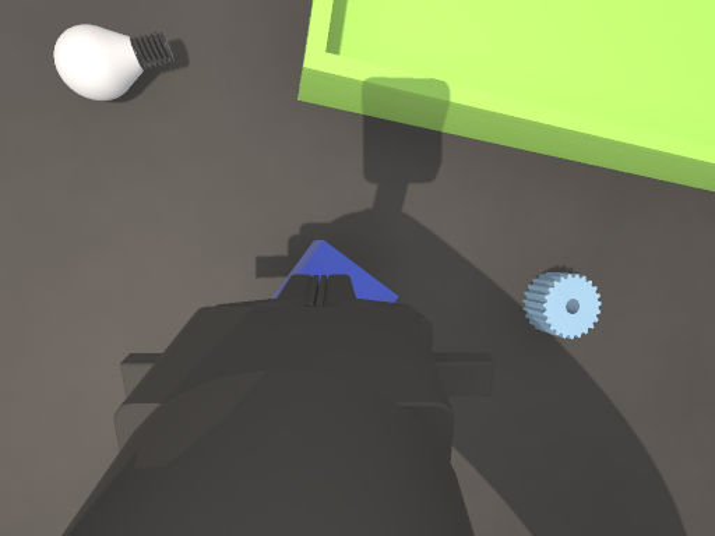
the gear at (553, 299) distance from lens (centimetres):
23.7
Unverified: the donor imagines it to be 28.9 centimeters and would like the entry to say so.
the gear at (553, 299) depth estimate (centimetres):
23.7
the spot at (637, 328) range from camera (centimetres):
27.1
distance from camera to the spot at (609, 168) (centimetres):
26.1
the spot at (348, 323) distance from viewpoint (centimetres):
9.6
